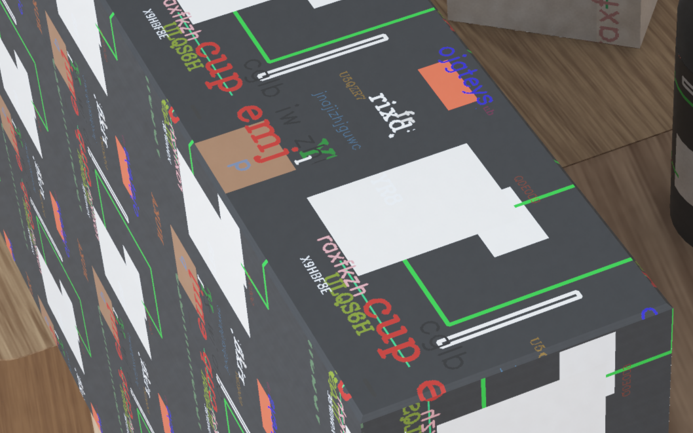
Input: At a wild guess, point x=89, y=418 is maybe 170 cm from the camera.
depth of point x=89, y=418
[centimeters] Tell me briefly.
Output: I'd estimate 183.5 cm.
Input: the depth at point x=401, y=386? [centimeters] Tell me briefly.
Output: The depth is 37.5 cm.
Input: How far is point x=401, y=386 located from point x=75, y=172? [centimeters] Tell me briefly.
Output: 18.2 cm
